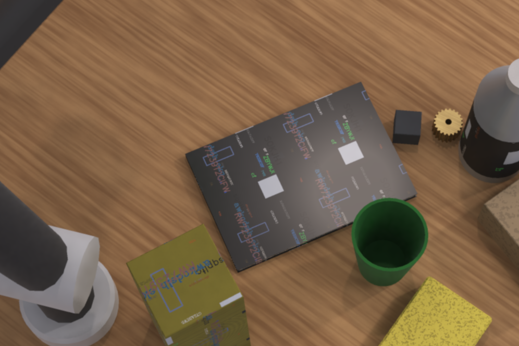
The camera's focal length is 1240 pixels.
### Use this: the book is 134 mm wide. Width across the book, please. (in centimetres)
13.4 cm

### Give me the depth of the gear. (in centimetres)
124.1 cm

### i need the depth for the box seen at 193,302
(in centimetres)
100 cm

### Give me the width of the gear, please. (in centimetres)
2.8 cm

